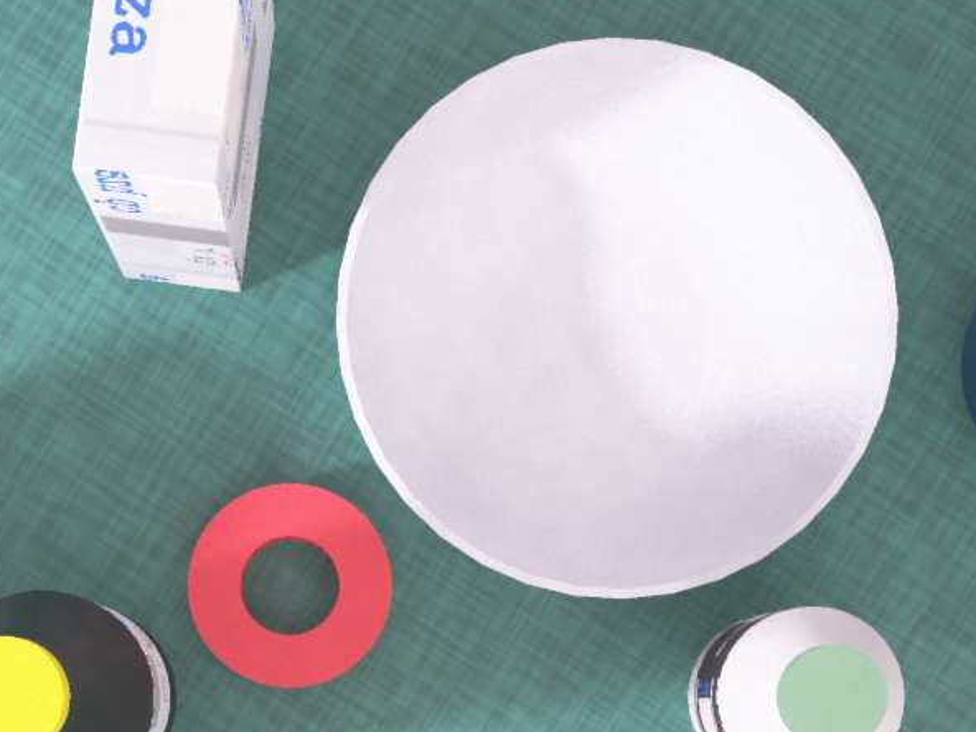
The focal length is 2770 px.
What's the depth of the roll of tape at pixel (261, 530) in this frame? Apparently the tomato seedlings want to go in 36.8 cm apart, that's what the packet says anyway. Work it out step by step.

Real size ≈ 6.5 cm
Opposite edges: (188, 585), (391, 585)
Size in the image = 391 - 188 = 203 px
Depth = focal length × real size / size in the image = 2770 × 6.5 / 203 = 88.7 cm
